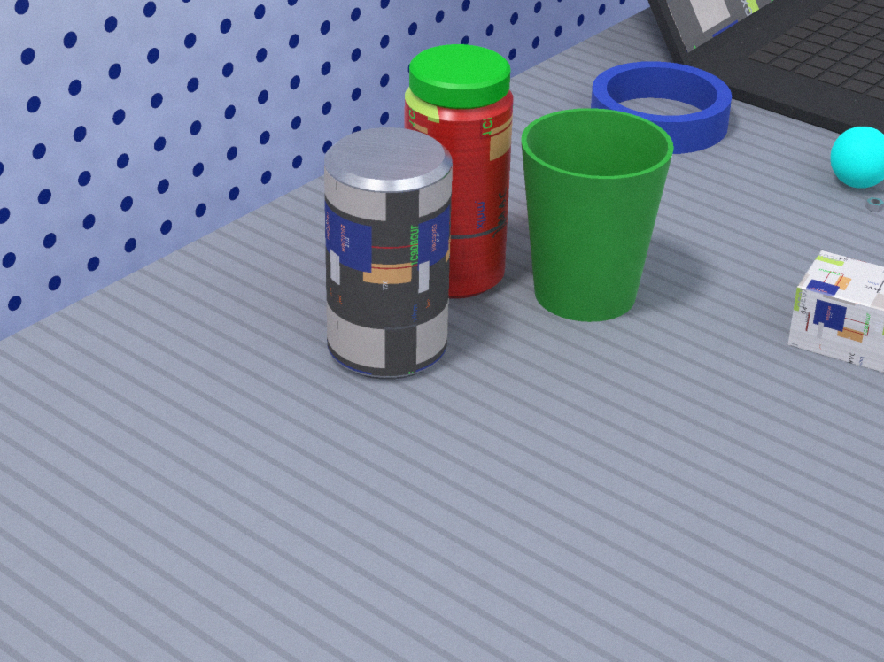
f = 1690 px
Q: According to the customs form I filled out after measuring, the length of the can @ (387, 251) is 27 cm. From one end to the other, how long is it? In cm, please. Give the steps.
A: True size ~ 27.0 cm (from the question)
No estimate is needed, so the answer is 27.0 cm.
